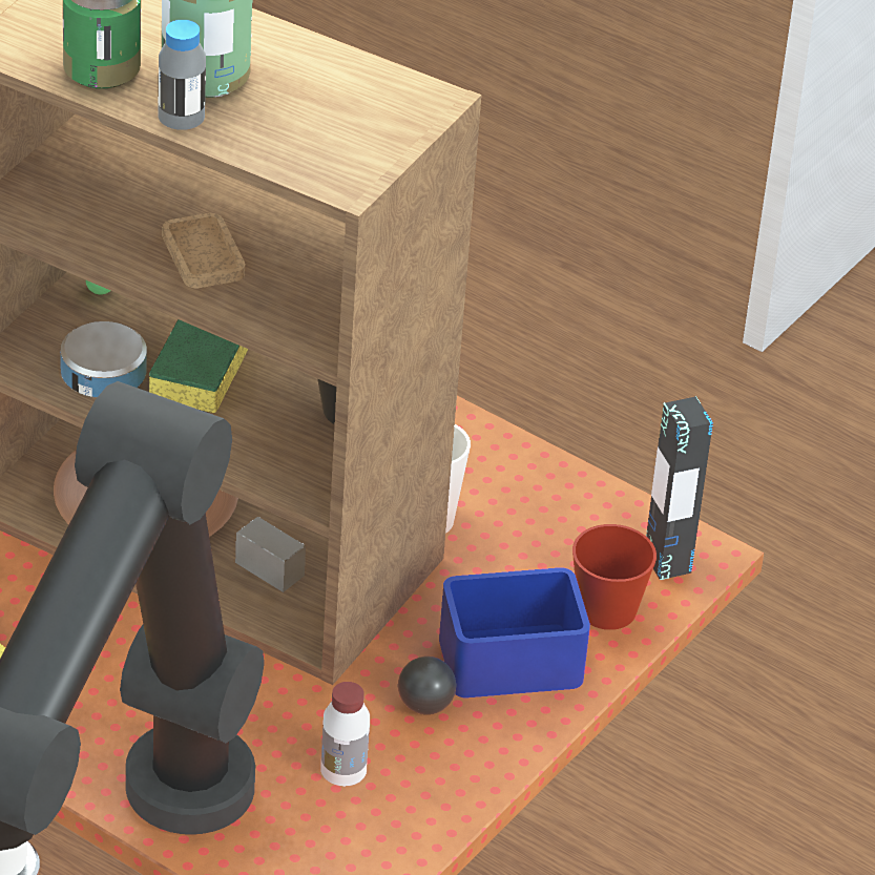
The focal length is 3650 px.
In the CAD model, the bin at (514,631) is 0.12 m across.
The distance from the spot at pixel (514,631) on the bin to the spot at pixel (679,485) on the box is 0.18 m.
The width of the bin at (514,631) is 0.12 m.
